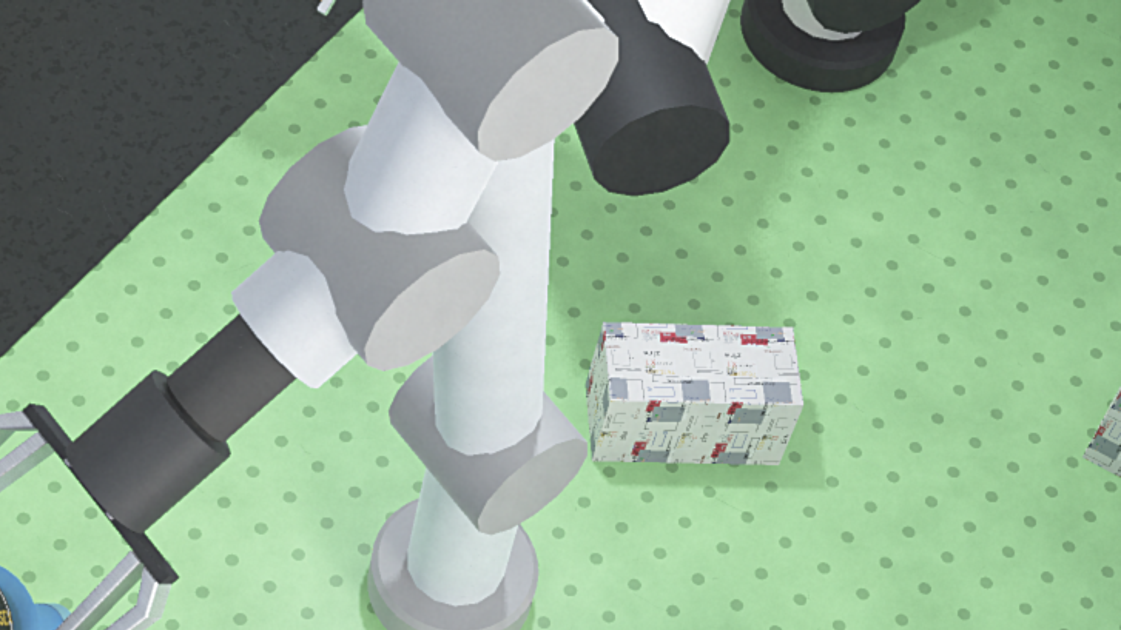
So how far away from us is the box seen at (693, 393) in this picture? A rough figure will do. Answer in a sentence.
The depth is 187 centimeters.

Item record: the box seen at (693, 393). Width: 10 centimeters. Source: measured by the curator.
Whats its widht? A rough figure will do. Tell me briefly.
10 centimeters wide.

